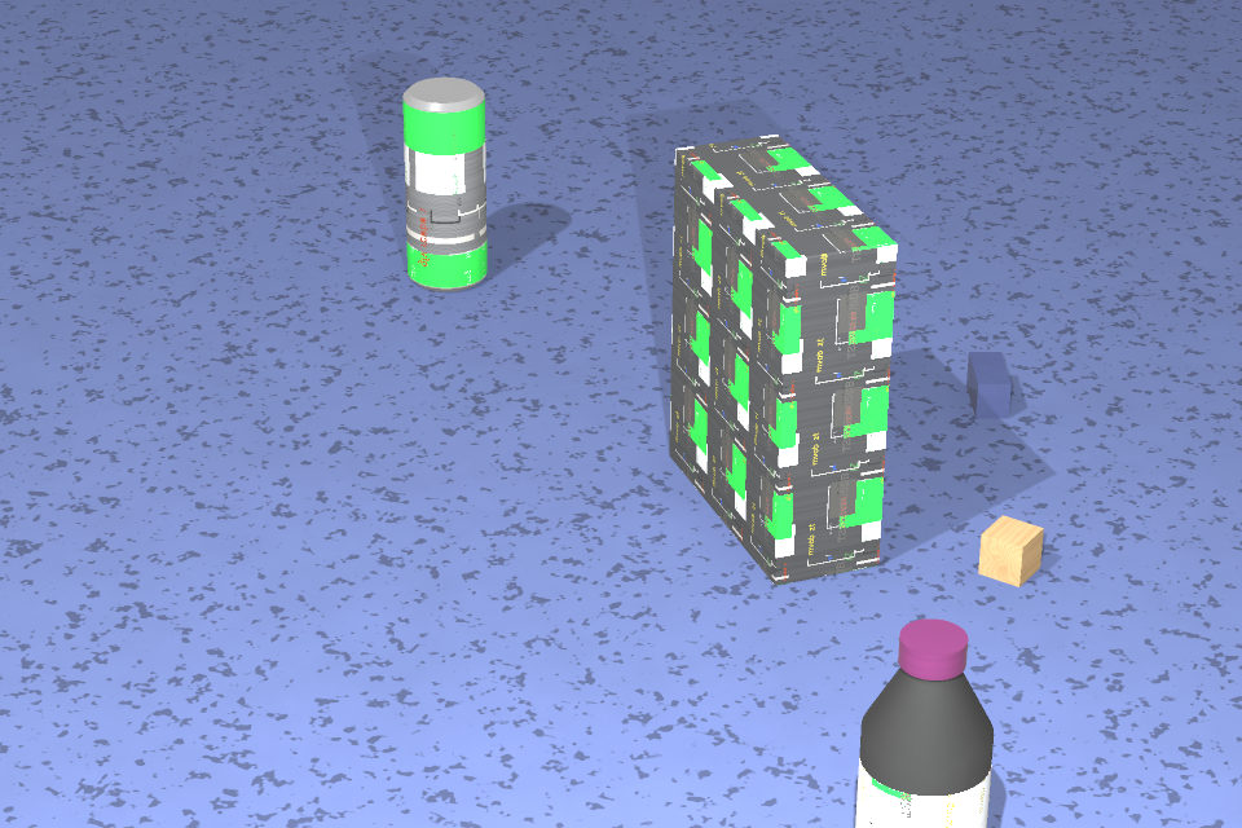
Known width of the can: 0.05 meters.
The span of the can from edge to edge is 0.05 meters.
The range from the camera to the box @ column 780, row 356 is 1.52 meters.
